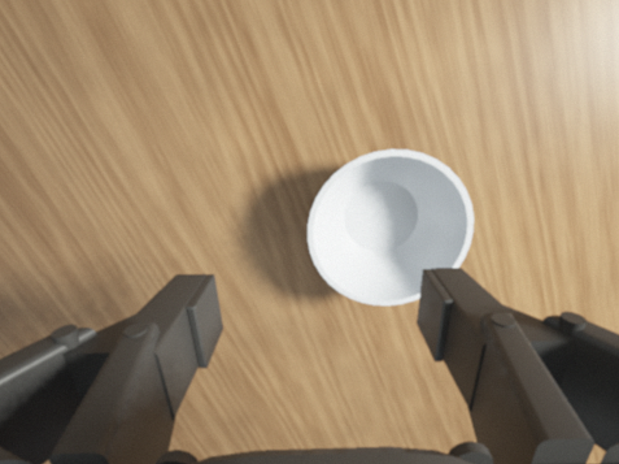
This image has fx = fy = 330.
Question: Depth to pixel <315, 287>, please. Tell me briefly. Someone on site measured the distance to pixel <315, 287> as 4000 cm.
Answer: I think there's been a mix-up: it looks like 22.8 cm, not 4000 cm.

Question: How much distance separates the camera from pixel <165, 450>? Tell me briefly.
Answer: 6.7 cm, roughly.

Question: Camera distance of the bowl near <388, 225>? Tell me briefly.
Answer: It's about 20.5 cm away.

